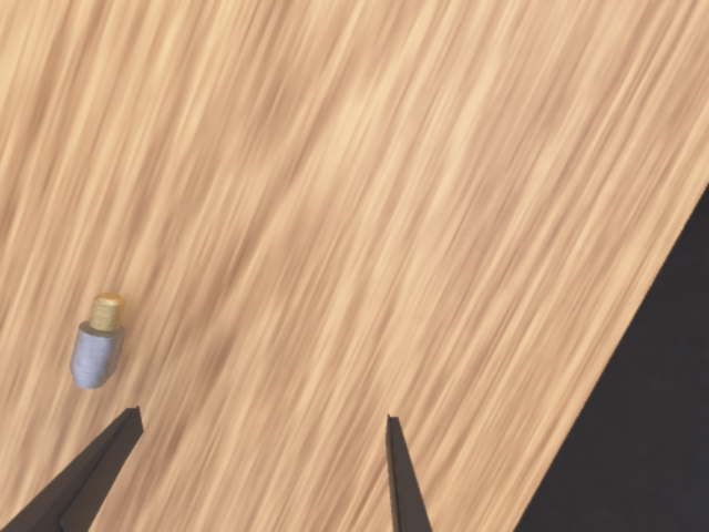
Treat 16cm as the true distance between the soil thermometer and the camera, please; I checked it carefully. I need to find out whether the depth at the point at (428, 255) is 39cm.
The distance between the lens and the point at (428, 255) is 18cm.
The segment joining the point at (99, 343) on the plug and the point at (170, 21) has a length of 12cm.
